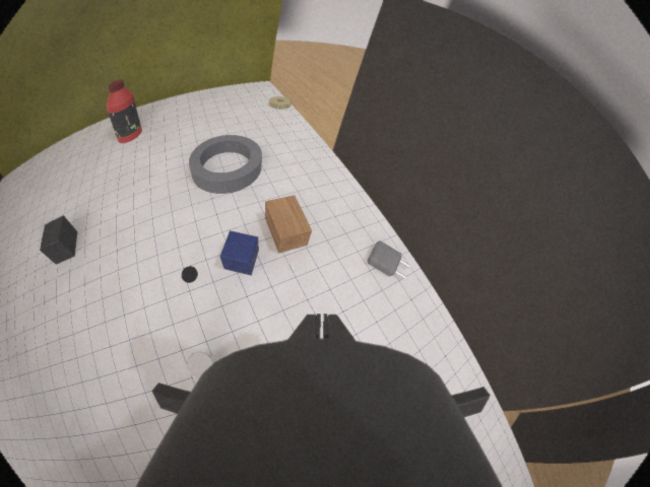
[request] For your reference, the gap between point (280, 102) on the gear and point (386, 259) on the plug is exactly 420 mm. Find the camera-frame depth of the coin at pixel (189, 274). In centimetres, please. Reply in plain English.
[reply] Depth: 24.9 cm.
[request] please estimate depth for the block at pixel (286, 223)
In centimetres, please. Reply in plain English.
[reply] 27.7 cm.
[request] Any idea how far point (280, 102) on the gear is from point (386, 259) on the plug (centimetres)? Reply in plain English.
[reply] It comes to 42 cm.
